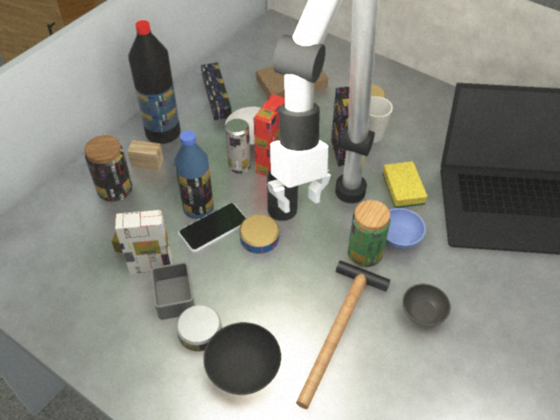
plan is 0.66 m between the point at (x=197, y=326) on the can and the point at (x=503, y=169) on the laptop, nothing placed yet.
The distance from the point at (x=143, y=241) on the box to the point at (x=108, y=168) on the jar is 0.21 m.
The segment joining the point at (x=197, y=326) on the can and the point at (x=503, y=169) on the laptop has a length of 0.8 m.
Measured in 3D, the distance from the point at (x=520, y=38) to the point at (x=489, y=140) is 0.27 m.
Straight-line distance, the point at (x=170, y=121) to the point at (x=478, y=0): 0.78 m.
